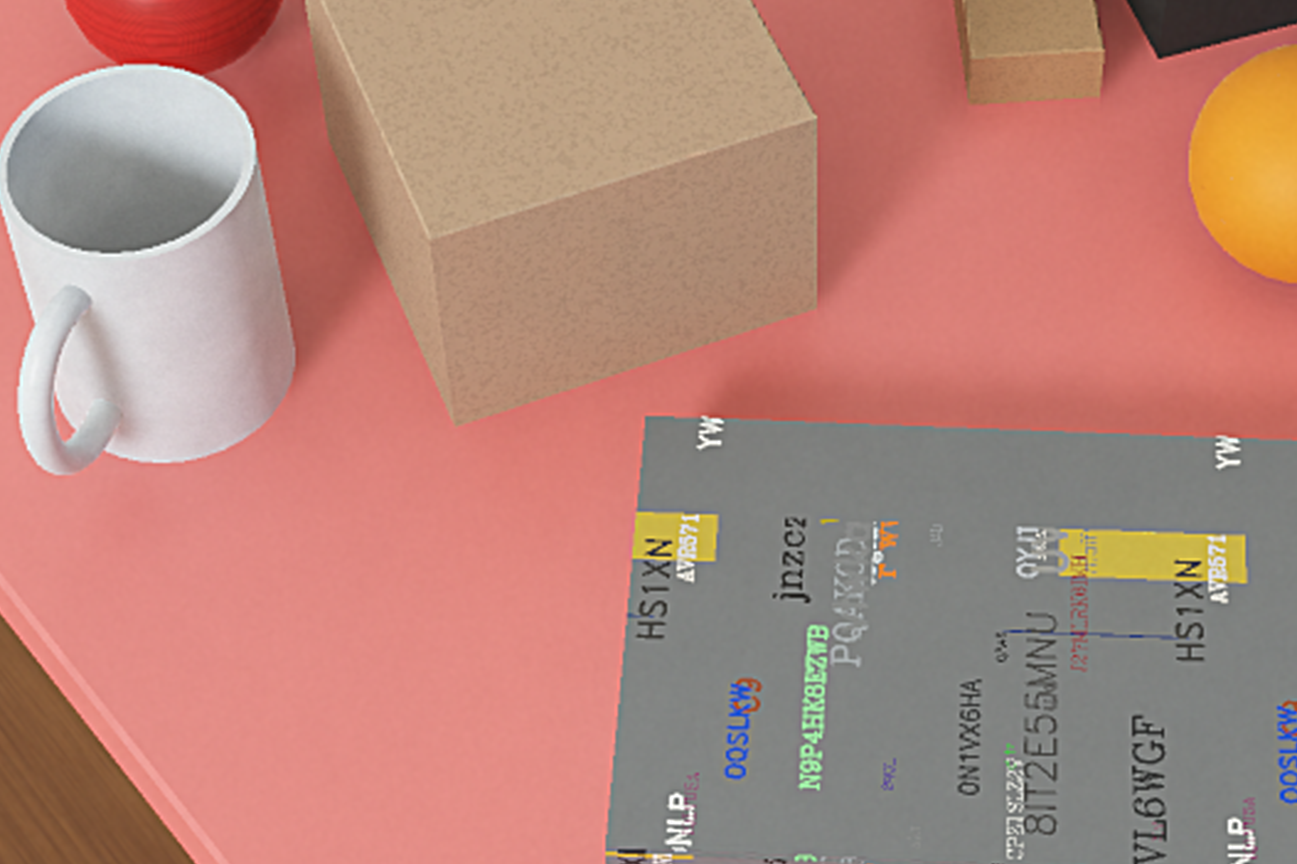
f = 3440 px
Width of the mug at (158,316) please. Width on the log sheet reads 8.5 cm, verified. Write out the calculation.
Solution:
Real size: about 8.5 cm (your figure)
No estimate is needed, so the answer is 8.5 cm.
